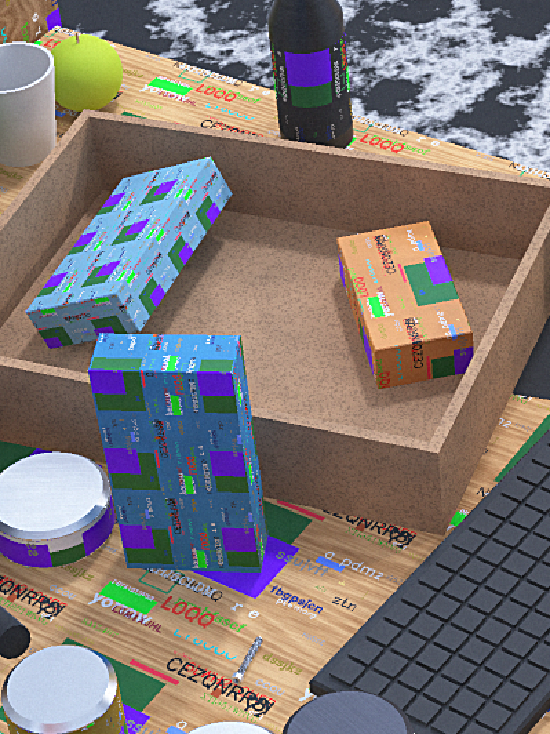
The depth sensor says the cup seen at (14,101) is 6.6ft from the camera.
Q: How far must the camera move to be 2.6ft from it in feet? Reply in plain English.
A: That comes to 4ft.
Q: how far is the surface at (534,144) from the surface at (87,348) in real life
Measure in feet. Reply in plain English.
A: Straight line: 6.5ft.
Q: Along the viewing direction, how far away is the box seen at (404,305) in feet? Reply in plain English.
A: That's 5.9ft.
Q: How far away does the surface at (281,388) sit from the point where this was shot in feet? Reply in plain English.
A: Depth: 5.9ft.
